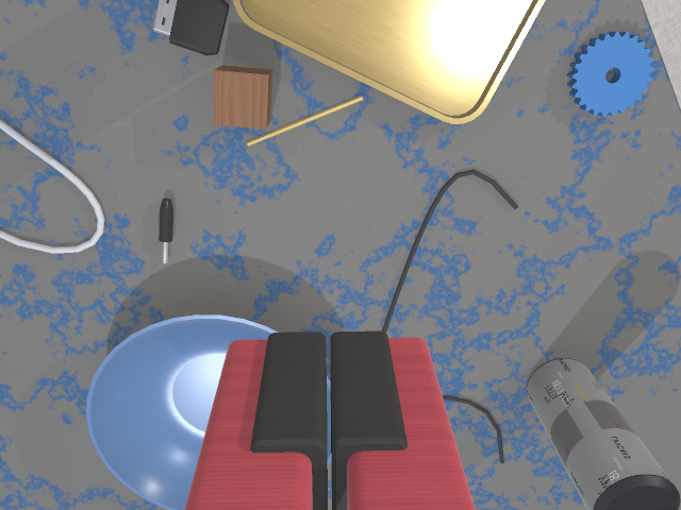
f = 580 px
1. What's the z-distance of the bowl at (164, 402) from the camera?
47 cm
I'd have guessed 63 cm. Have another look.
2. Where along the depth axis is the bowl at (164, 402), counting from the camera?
47 cm
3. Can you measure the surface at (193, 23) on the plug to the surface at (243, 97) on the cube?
5 cm
